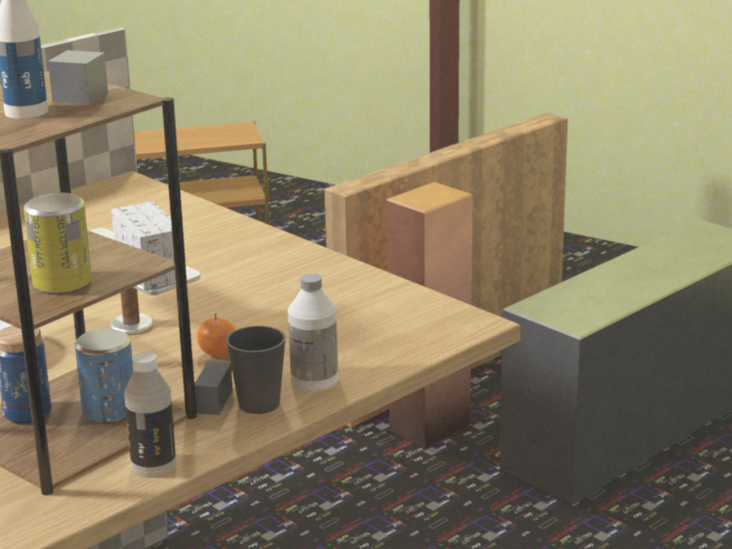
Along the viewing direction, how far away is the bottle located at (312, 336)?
6.7 feet
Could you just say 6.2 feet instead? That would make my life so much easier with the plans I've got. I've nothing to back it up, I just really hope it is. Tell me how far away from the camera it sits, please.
6.7 feet
